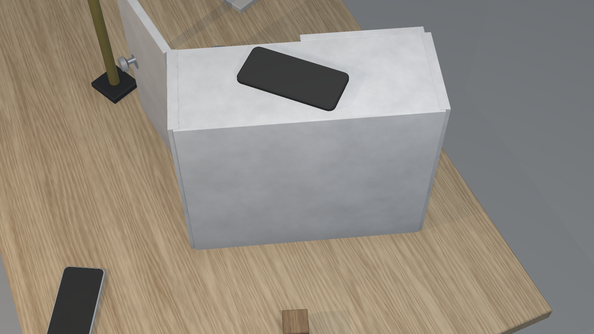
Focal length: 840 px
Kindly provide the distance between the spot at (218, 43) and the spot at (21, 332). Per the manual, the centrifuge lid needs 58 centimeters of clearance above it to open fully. Somewhere around 89 centimeters.
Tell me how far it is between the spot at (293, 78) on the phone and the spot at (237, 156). Roughly 14 centimeters.
